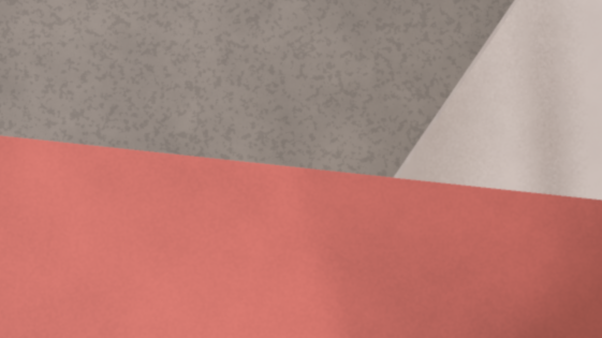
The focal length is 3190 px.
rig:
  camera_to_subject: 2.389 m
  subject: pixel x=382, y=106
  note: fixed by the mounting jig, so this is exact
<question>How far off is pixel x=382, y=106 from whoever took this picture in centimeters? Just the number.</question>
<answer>238.9</answer>
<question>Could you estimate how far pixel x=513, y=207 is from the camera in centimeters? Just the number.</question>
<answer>70.7</answer>
